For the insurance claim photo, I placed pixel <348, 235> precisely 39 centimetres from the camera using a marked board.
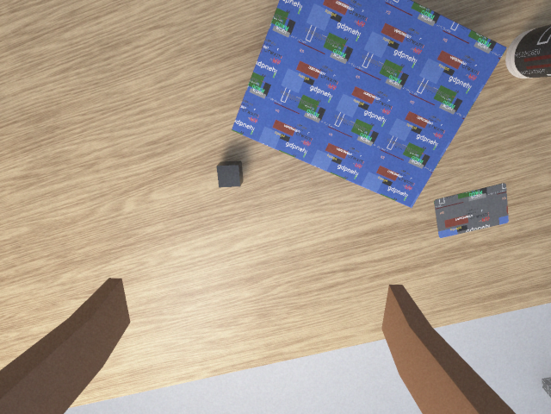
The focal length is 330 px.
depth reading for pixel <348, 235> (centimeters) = 39
